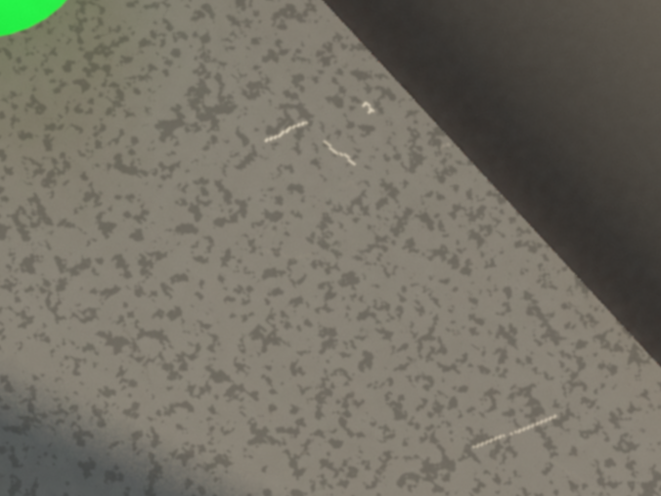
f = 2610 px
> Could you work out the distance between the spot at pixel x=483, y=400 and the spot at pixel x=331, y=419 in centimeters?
Just about 3.8 cm.
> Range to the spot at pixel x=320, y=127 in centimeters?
It's 65.1 cm away.
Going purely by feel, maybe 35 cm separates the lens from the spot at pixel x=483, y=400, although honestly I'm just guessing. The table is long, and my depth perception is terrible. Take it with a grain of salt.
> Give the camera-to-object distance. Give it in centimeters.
It's about 62.6 cm away.
